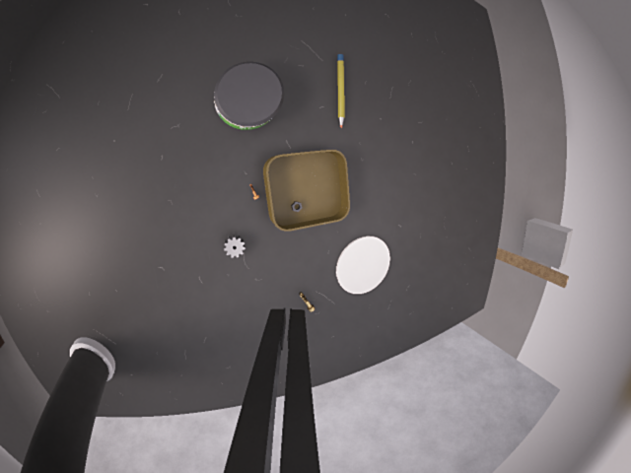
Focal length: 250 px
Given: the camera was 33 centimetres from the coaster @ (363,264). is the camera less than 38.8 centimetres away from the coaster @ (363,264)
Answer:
Yes.
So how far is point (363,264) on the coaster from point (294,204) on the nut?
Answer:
12.8 centimetres.
